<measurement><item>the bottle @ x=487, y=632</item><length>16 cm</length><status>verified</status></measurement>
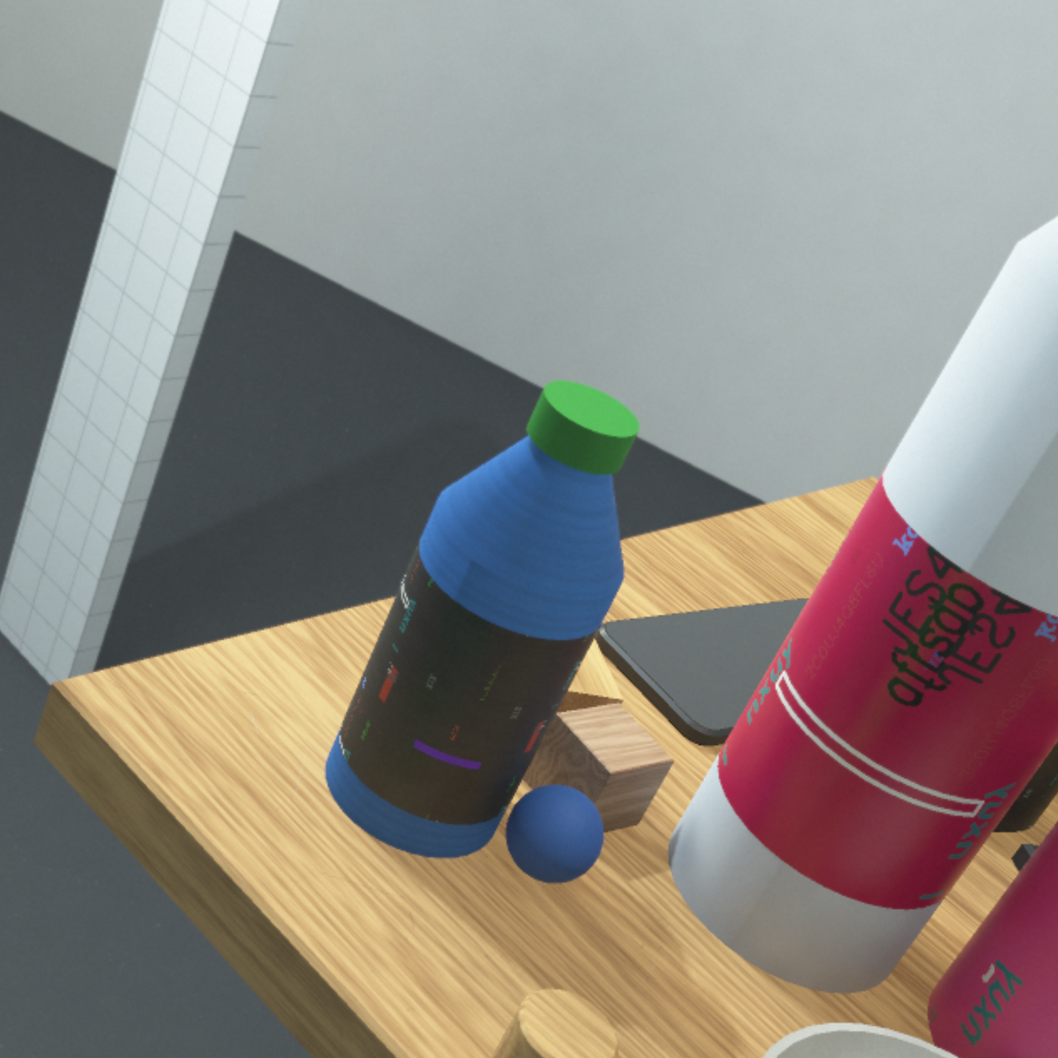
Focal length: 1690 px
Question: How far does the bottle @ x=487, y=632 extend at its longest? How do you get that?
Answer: Real span ≈ 16.0 cm (given)
So the length is 16.0 cm.
